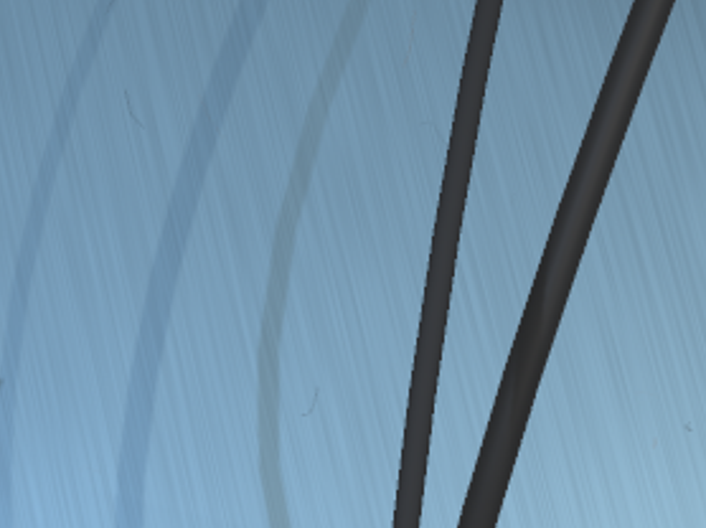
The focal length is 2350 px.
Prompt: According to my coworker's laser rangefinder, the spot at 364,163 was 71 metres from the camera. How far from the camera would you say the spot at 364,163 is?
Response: Roughly 0.56 metres. The 71 metres figure must have the wrong number or unit.

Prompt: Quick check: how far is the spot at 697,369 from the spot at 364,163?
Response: 0.092 metres.

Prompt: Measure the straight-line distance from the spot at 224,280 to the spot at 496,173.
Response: 0.07 metres.

